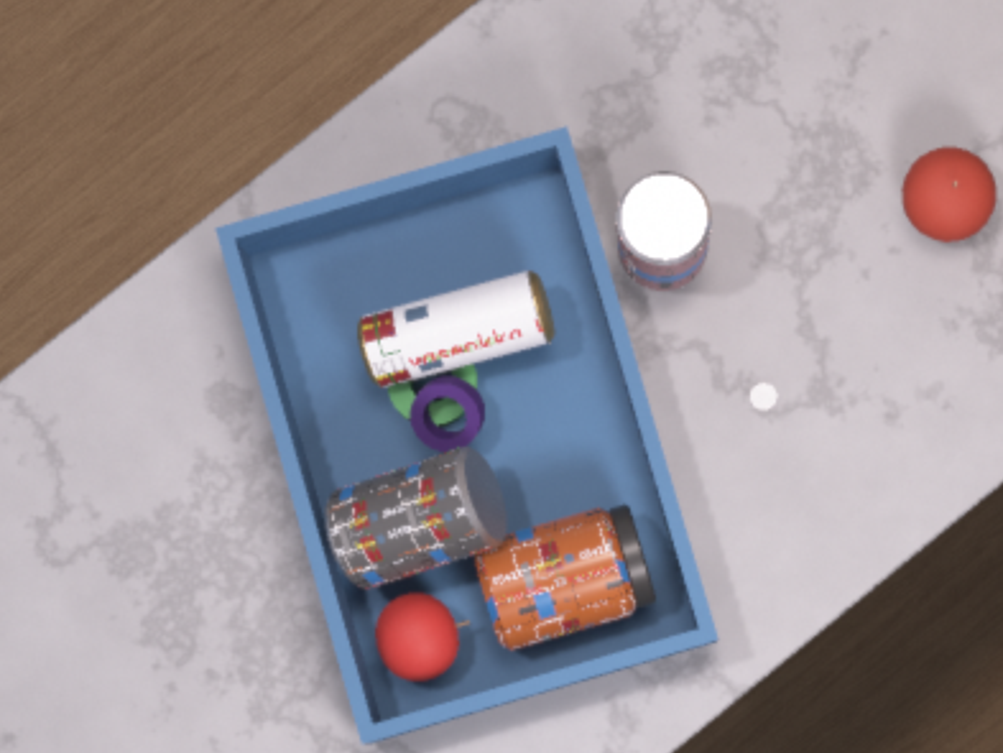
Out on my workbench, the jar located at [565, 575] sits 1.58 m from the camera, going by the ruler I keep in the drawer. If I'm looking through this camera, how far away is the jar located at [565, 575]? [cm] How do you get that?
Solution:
Depth ≈ 158.0 cm (from the question)
So the depth is 158.0 cm.
